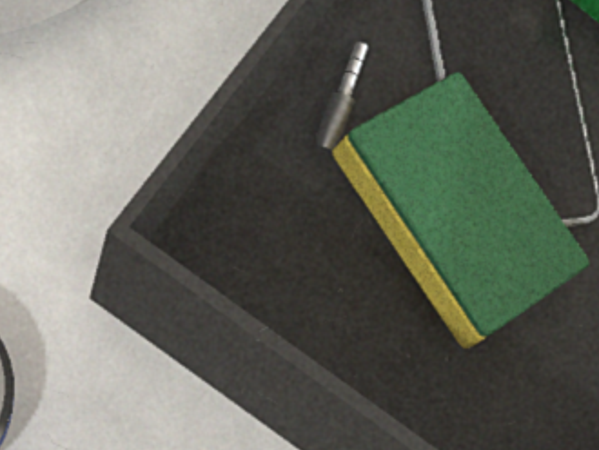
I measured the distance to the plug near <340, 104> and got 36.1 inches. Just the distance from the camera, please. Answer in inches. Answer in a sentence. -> The scene depth at the plug near <340, 104> is 36.1 inches.
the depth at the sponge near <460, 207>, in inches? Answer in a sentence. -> Measured from the camera, the sponge near <460, 207> is 34.7 inches away.
